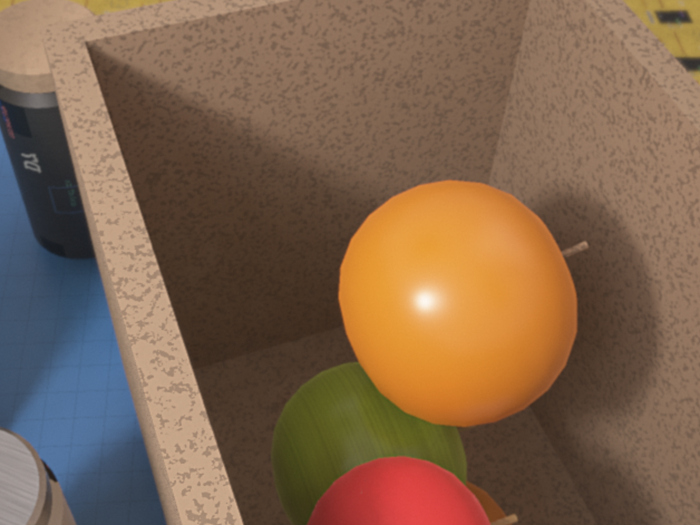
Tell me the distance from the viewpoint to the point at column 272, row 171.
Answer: About 40.7 centimetres.
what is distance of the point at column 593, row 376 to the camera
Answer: Maybe 42.2 centimetres.
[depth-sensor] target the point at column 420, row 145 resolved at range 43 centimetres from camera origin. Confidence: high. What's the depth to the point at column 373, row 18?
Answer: The depth is 36.4 centimetres.
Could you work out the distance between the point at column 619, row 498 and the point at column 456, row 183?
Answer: 19.2 centimetres
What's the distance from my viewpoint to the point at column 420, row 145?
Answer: That's 43 centimetres.
